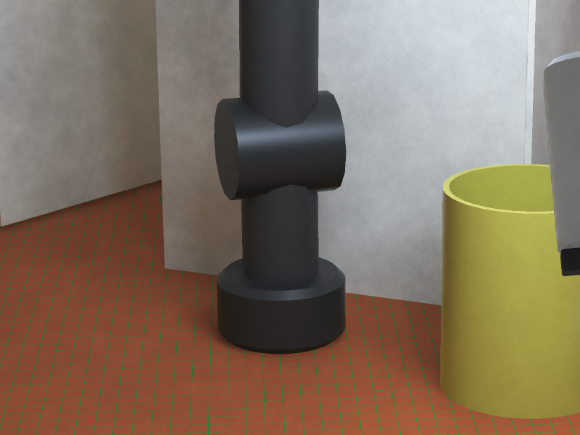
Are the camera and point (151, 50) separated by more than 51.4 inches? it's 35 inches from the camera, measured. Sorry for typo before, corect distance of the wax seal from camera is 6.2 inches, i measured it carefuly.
no

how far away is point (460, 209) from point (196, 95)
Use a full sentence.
Measured point to point, point (196, 95) and point (460, 209) are 6.7 inches apart.

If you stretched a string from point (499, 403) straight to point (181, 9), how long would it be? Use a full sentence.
The straight-line distance between point (499, 403) and point (181, 9) is 8.6 inches.

